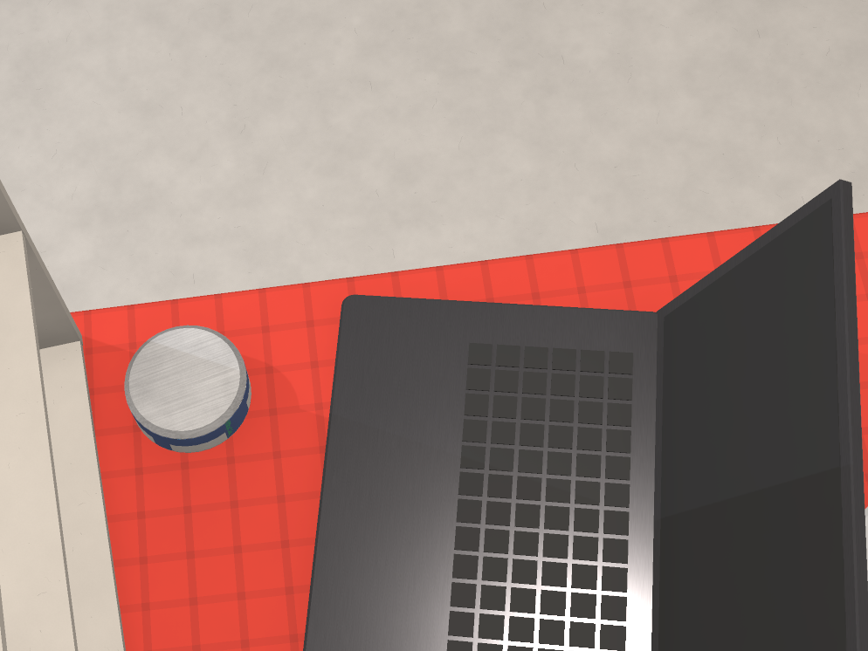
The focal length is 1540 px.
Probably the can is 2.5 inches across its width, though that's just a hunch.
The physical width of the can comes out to 3.3 inches.
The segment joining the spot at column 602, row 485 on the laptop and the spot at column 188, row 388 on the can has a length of 11.2 inches.
